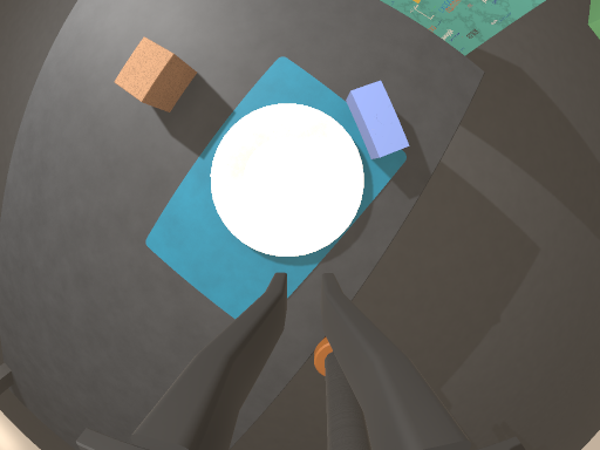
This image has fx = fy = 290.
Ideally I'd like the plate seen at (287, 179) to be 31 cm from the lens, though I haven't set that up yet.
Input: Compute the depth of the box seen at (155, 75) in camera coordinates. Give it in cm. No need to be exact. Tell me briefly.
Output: Measured from the camera, the box seen at (155, 75) is 33 cm away.
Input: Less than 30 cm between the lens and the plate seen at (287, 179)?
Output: No
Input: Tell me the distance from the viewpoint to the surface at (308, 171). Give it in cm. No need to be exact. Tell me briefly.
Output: The camera sees the surface at (308, 171) at a depth of 43 cm.
